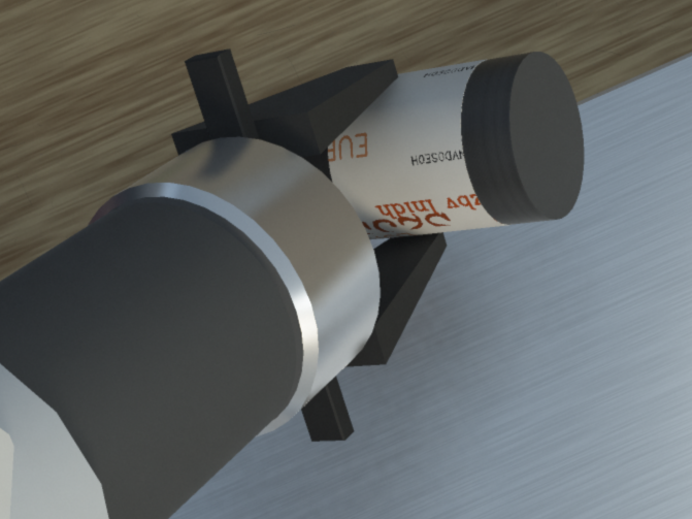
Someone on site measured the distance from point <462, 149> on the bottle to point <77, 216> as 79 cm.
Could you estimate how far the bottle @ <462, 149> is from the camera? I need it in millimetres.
314
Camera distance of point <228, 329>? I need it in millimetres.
250
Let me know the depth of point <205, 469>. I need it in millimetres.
249
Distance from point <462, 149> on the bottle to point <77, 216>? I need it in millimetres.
790
